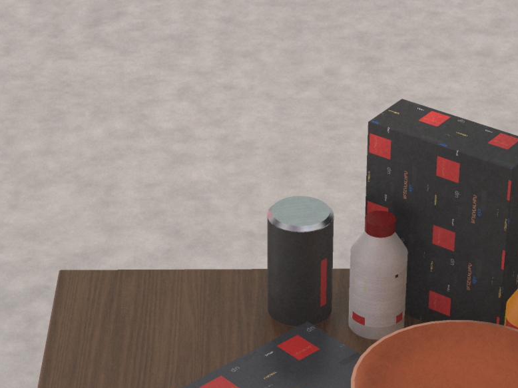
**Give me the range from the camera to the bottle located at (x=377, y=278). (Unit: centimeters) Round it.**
About 161 cm from the camera.

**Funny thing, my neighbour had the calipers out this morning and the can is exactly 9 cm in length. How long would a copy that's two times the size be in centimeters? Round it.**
That comes to 18 cm.

